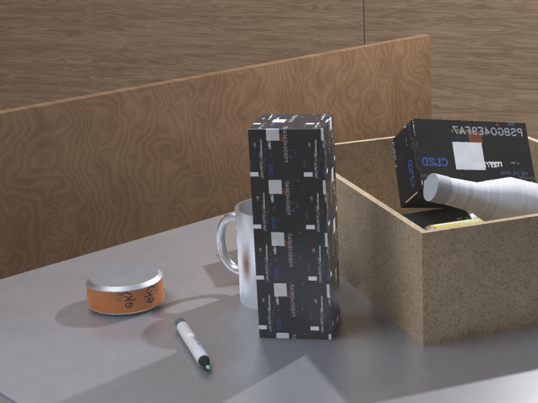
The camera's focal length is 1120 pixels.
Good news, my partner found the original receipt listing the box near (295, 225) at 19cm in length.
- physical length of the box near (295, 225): 19cm
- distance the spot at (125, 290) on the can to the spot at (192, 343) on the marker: 11.4cm
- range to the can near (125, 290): 100.6cm
